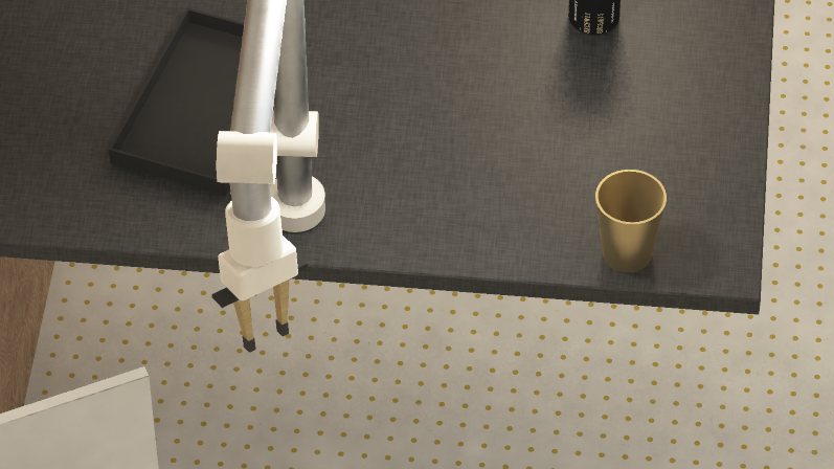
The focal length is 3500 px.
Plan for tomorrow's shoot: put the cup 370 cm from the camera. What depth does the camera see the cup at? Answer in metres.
4.22 metres.
